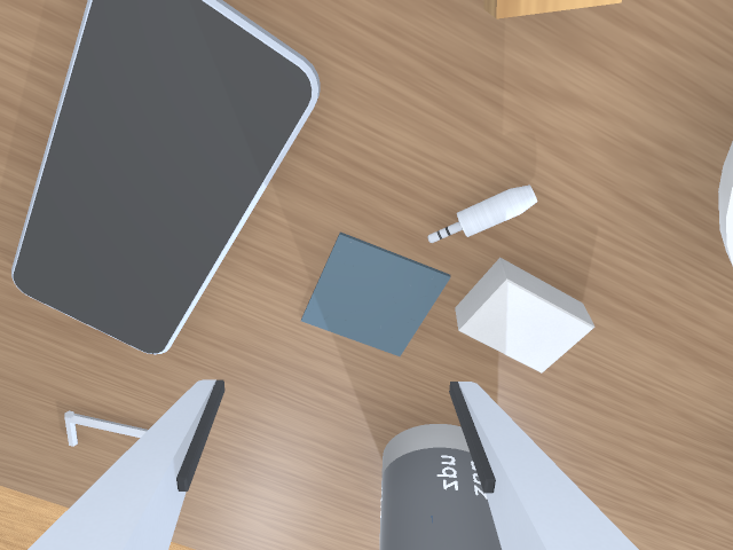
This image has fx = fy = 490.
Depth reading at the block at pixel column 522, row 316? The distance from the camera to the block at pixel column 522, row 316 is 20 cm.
20 cm

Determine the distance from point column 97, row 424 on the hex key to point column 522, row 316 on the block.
24 cm

